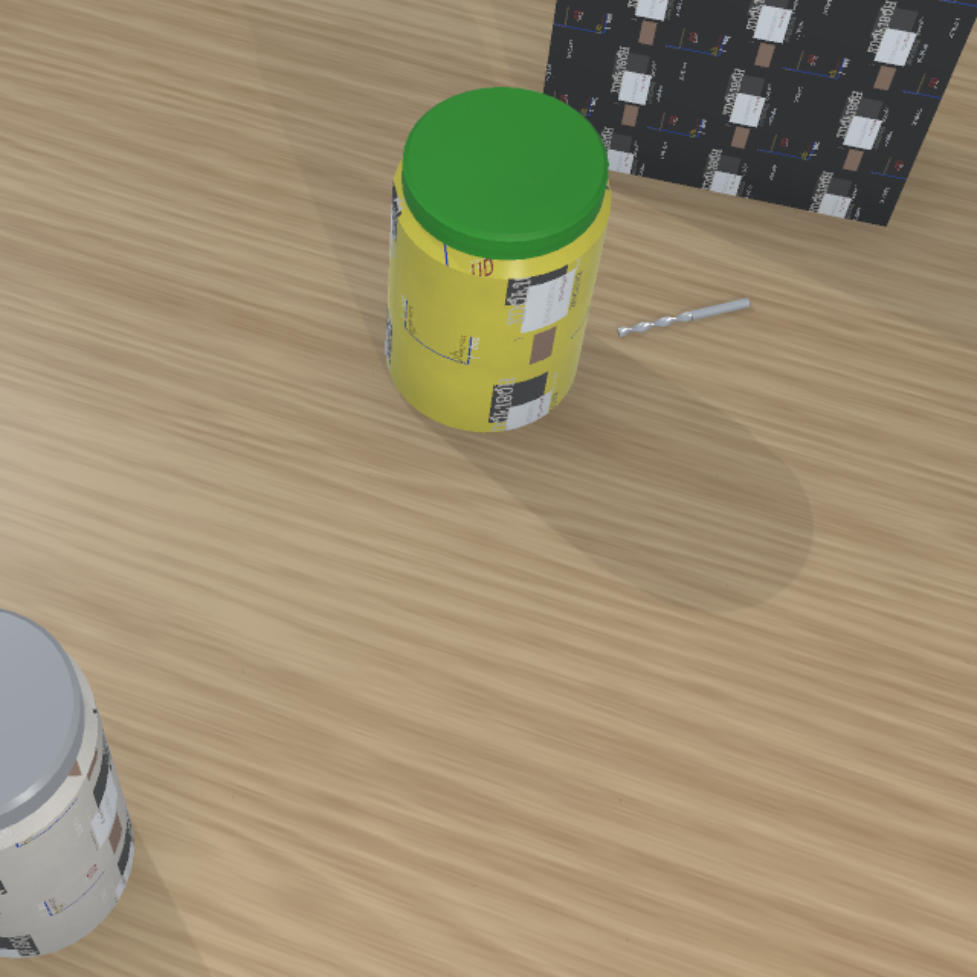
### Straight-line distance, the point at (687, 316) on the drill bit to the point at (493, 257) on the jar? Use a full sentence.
The direct distance between the point at (687, 316) on the drill bit and the point at (493, 257) on the jar works out to 168mm.

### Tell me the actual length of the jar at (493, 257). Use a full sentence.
The overall length of the jar at (493, 257) works out to 148mm.

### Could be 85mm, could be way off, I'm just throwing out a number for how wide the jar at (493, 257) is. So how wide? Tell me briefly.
The jar at (493, 257) measures 84mm across.

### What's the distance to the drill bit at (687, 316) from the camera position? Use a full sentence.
Measured from the camera, the drill bit at (687, 316) is 765mm away.

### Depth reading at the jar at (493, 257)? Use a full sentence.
The z-distance from the camera to the jar at (493, 257) is 635mm.

